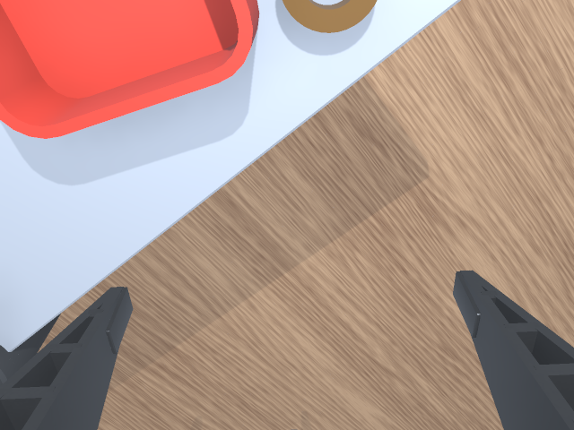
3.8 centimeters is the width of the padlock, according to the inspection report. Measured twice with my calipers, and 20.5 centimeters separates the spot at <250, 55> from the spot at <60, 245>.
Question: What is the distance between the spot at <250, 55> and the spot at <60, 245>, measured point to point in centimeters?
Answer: 20.5

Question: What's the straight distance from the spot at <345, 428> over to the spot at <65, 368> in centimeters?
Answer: 158.1

